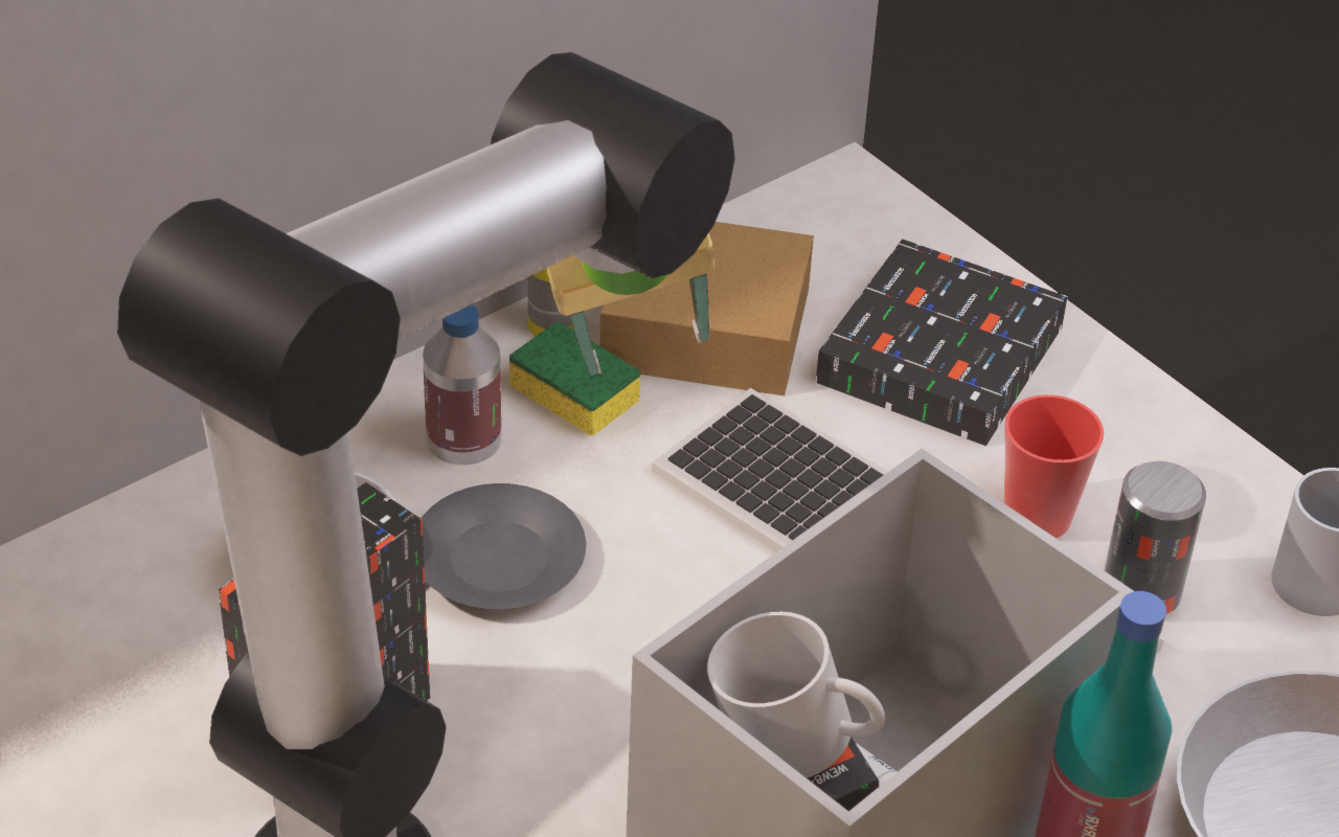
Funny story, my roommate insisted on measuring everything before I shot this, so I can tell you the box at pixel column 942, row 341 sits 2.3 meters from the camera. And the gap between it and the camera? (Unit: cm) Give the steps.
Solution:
Distance from the camera = 230.0 cm (given)
No estimate is needed, so the answer is 230.0 cm.
